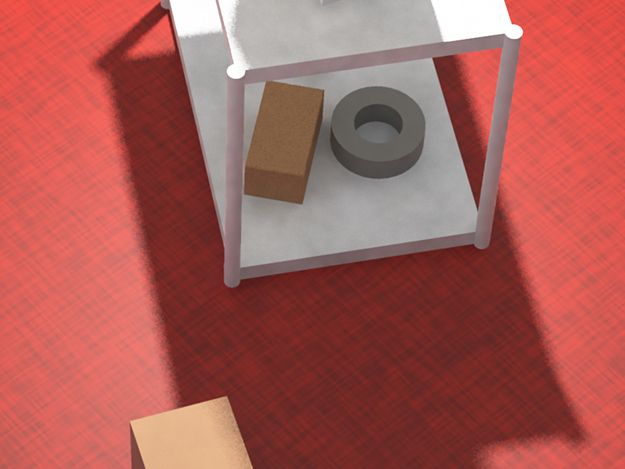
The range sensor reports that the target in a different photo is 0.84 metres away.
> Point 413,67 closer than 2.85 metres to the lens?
yep
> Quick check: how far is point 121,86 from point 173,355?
about 0.22 metres
